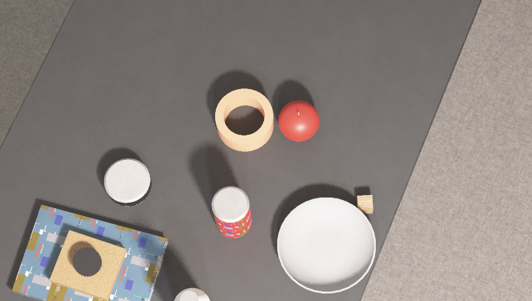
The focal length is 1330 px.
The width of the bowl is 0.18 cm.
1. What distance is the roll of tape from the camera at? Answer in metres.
2.48 meters.
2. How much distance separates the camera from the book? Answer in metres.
2.41 meters.
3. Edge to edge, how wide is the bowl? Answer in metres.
Roughly 0.18 meters. The 0.18 cm figure must have the wrong number or unit.
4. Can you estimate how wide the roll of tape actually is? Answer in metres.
0.11 meters.
